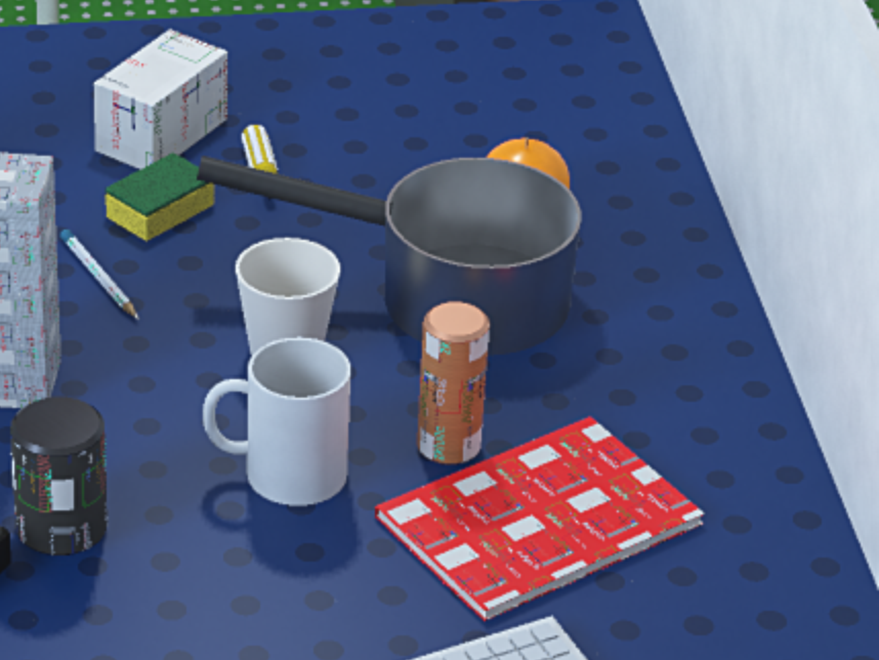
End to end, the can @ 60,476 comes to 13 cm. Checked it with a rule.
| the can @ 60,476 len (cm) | 13 |
